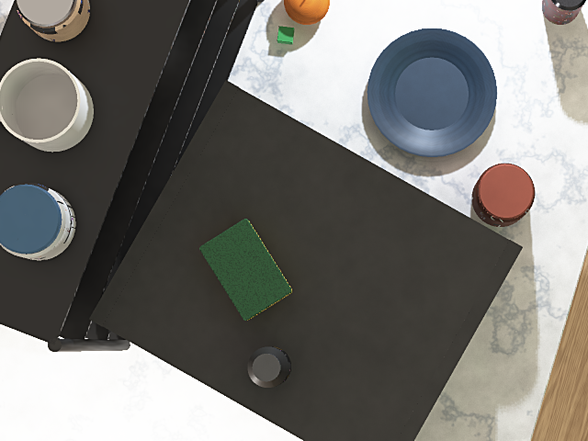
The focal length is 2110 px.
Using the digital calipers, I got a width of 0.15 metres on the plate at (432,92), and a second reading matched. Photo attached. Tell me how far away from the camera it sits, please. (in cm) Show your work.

Physical span ≈ 15.0 cm, as given
Endpoints: (367, 92), (496, 92)
Apparent span = 496 − 367 = 129 px
Distance = focal length × physical span / apparent span = 2110 × 15.0 / 129 = 245.3 cm
